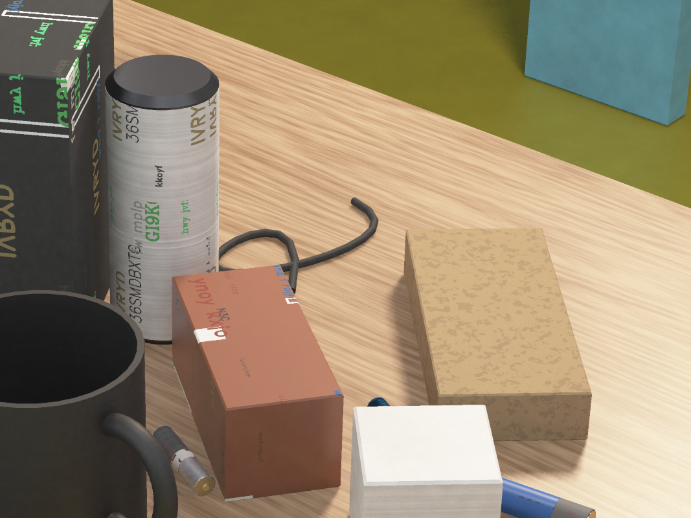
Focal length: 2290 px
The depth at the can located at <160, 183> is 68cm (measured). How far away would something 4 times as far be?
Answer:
272cm
